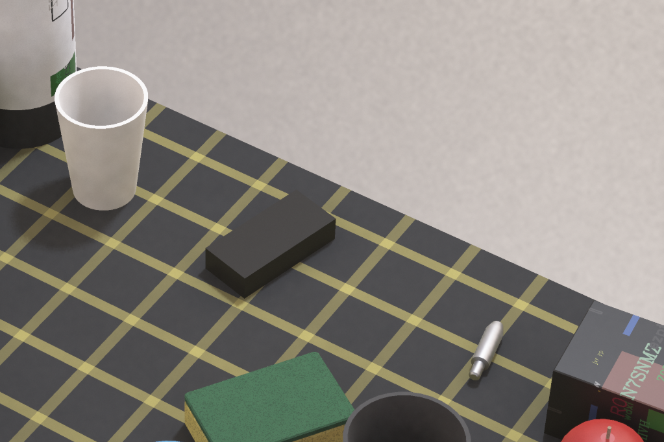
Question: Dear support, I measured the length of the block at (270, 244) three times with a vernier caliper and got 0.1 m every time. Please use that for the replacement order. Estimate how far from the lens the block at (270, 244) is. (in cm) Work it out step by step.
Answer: Physical span = 10.0 cm, as given
Opposite edges: (218, 277), (322, 209)
Span in the image = sqrt((322 - 218)^2 + (277 - 209)^2) = 124 px
Focal length ≈ 2600 px
Depth = focal length * physical span / span in the image = 2600 * 10.0 / 124 = 209.7 cm
